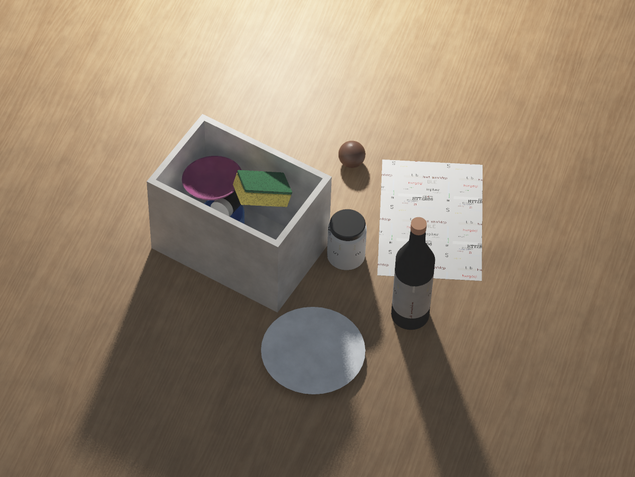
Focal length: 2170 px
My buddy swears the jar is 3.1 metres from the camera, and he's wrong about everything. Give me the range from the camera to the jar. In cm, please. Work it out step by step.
Real size ~ 7.6 cm
Opposite edges: (327, 238), (365, 240)
Apparent size = sqrt((365 - 327)**2 + (240 - 238)**2) = 38 px
Depth = focal length * real size / apparent size = 2170 * 7.6 / 38 = 434.0 cm
